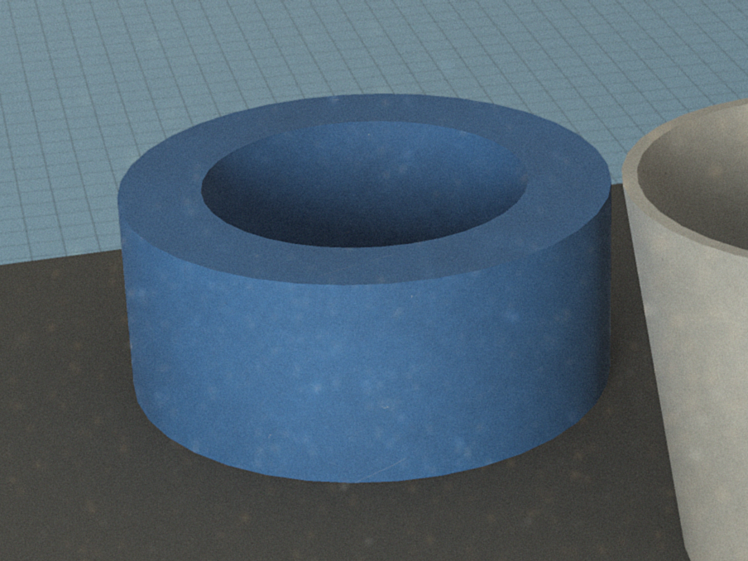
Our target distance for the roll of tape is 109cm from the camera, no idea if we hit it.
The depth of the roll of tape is 52.2cm.
